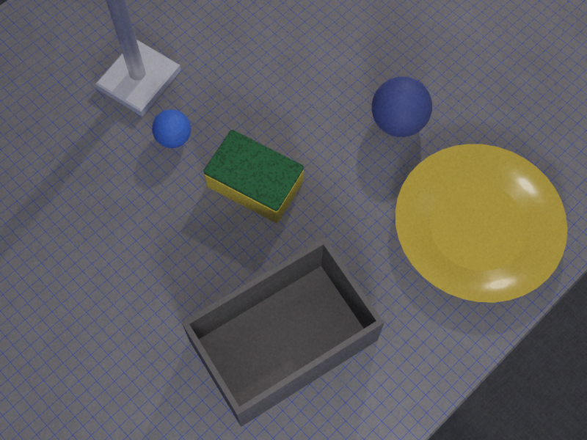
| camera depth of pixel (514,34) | 102.3 cm |
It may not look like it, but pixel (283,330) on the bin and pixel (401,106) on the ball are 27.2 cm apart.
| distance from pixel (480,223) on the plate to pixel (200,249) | 30.8 cm |
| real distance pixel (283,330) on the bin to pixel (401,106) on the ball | 27.2 cm |
